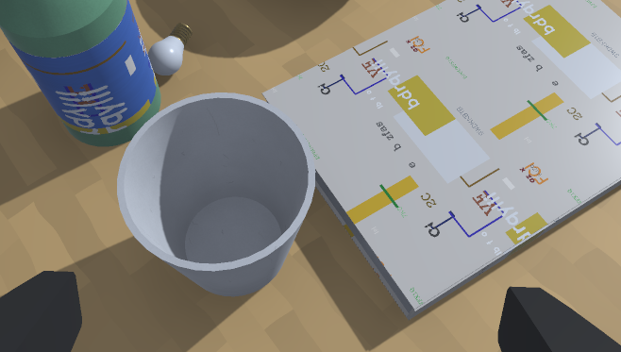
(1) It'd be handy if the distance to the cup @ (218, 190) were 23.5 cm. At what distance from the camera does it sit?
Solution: Around 32.7 cm.
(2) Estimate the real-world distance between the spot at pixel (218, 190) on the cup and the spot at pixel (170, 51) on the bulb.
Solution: About 9.7 cm apart.
